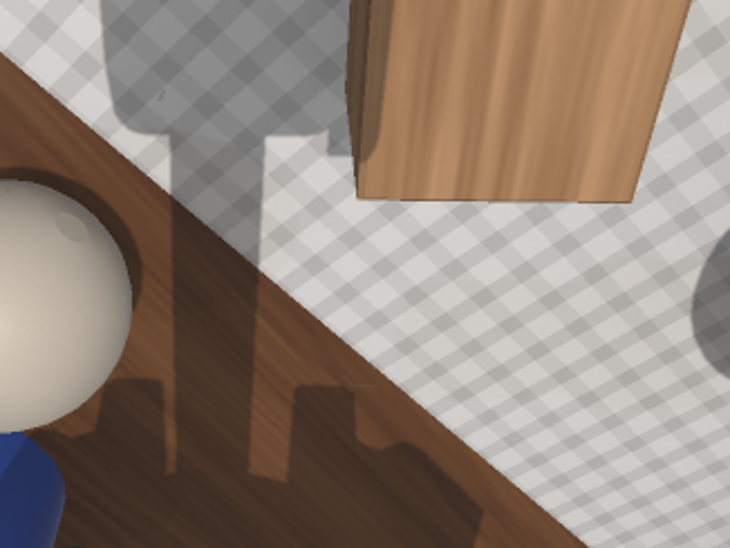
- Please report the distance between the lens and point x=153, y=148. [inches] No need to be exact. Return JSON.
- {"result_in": 5}
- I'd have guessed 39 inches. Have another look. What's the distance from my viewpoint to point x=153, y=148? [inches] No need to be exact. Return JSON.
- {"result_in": 5}
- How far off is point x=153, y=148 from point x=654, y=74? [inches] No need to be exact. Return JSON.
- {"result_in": 3}
